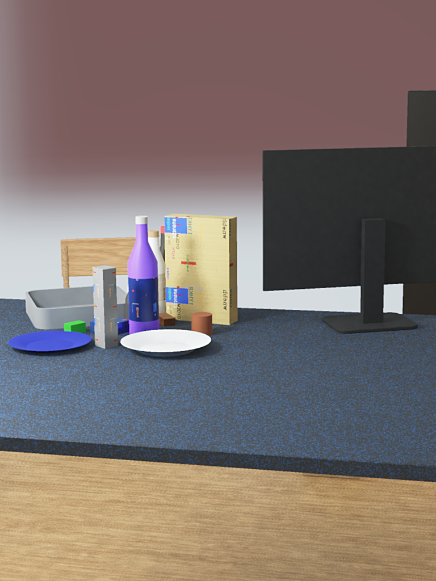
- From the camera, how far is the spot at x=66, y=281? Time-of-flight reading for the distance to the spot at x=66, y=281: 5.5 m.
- From what you told me, 5.5 m.
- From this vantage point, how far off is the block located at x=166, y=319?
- That's 3.08 m.
